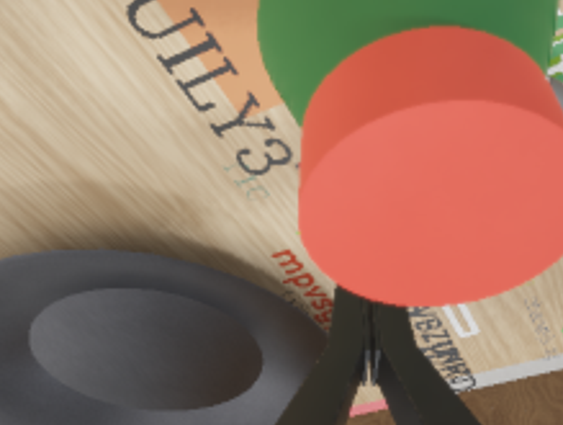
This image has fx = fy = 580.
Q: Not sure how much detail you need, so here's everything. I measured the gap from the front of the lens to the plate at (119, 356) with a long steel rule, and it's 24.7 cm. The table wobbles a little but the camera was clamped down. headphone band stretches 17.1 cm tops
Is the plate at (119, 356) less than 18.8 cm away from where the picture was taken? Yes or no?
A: No
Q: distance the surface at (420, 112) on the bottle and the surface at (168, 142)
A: Around 13.7 cm
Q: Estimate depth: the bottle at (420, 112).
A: Around 3.8 cm
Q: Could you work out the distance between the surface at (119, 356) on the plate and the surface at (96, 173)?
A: Around 9.8 cm
